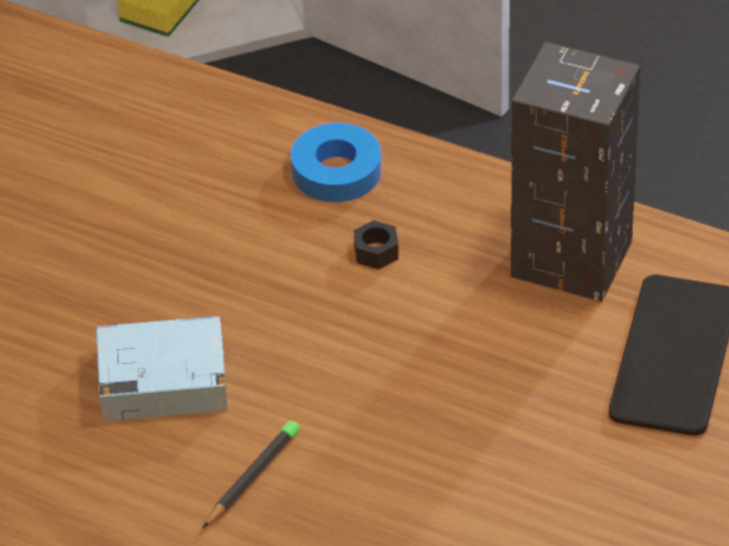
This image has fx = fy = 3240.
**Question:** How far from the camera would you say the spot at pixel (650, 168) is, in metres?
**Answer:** 3.47m

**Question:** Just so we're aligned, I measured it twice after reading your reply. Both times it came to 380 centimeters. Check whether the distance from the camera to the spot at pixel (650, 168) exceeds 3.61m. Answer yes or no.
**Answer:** Yes

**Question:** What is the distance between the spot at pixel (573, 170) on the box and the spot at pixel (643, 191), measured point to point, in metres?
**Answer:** 1.25m

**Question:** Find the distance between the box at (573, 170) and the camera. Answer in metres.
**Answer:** 2.53m

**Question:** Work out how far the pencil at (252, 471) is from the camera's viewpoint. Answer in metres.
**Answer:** 2.49m

